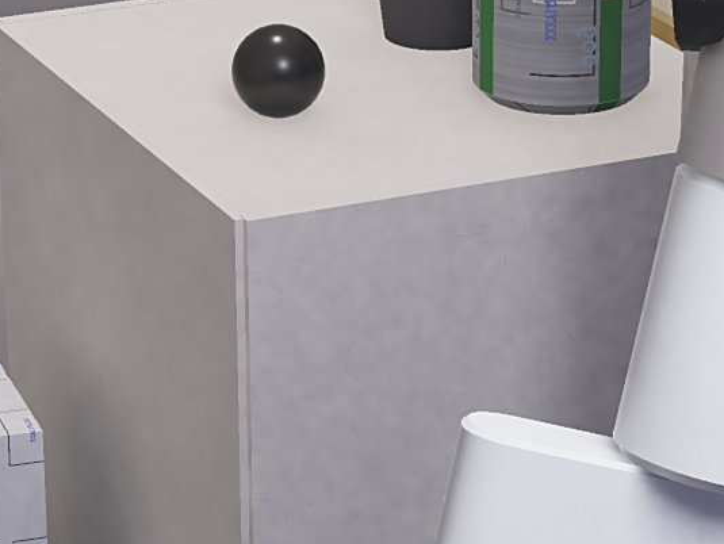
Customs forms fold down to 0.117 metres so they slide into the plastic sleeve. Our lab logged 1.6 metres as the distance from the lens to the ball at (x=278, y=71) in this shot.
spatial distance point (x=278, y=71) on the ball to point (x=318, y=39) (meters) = 0.139
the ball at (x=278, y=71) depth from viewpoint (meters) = 1.6
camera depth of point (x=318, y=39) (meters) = 1.736
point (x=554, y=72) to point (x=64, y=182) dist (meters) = 0.248
